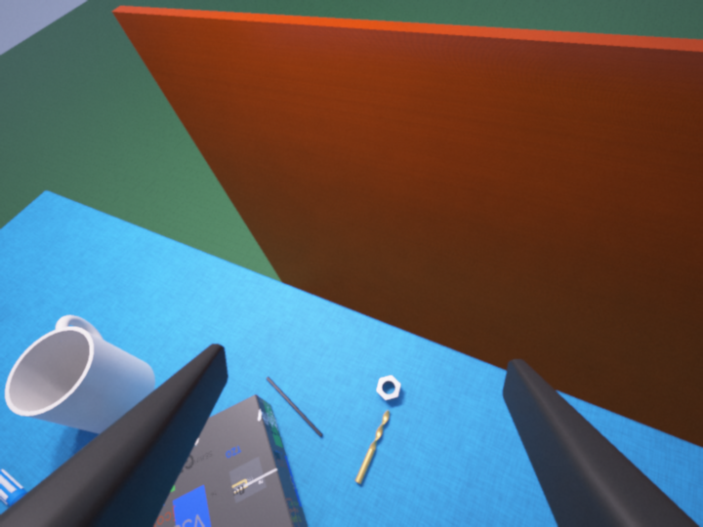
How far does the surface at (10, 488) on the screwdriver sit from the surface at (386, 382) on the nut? Approx. 35.4 cm.
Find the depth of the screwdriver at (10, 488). Approx. 33.7 cm.
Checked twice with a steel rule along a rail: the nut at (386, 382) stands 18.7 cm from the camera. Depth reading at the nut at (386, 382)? 18.7 cm.
